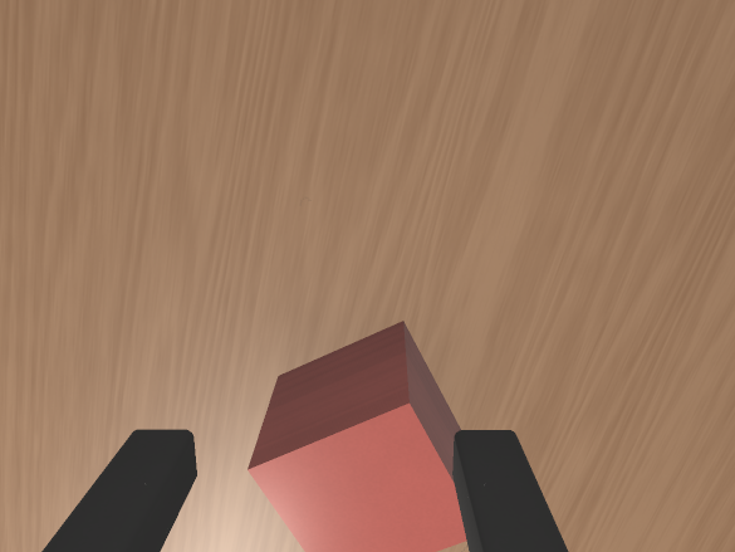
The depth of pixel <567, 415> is 17.4 centimetres.
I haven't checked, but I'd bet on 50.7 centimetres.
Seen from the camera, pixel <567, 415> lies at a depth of 17.4 centimetres.
